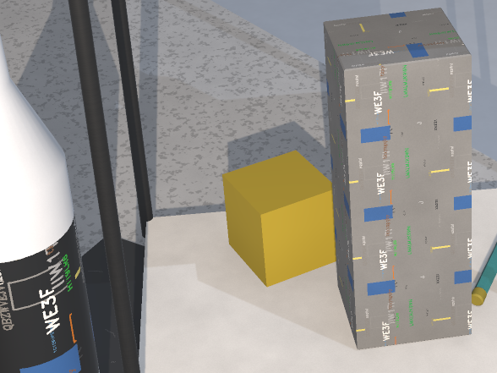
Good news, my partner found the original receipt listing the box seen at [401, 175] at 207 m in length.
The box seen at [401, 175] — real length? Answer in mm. It looks closer to 207 mm, so I'd double-check that 207 m.
